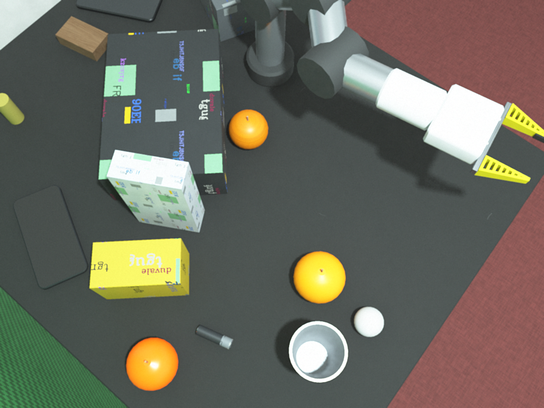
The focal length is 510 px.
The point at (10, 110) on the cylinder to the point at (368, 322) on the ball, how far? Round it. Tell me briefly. Roughly 62 centimetres.
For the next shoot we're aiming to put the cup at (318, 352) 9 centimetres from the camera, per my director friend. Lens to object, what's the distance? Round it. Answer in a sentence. Its depth is about 69 centimetres.
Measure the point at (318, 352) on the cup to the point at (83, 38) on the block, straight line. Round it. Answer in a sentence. I get 63 centimetres.
